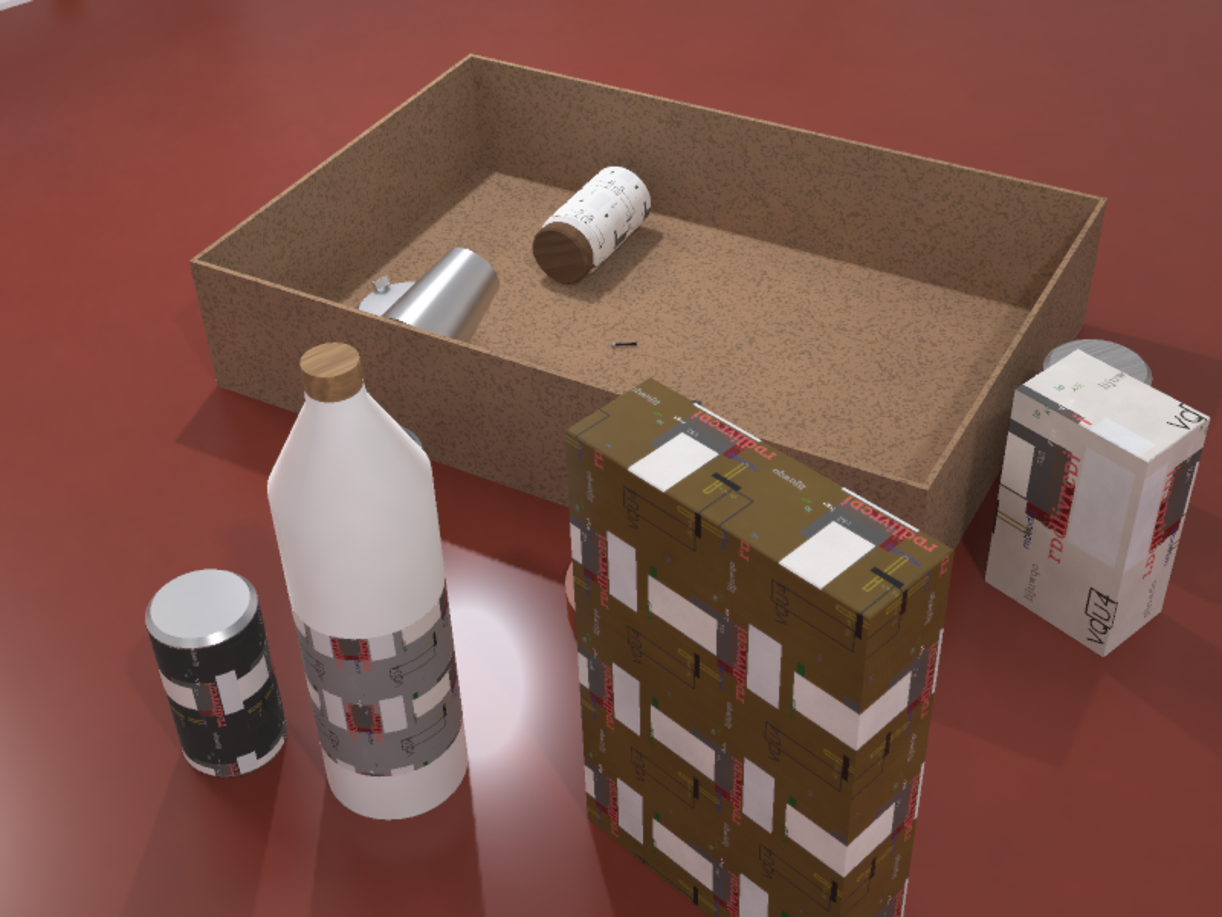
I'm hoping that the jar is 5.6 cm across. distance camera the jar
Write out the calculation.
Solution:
Physical size ~ 5.7 cm
Edge pixels: (568, 202), (614, 248)
Apparent size = sqrt((614 - 568)**2 + (248 - 202)**2) = 65 px
Focal length ~ 1640 px
Depth = focal length * physical size / apparent size = 1640 * 5.7 / 65 = 143.8 cm
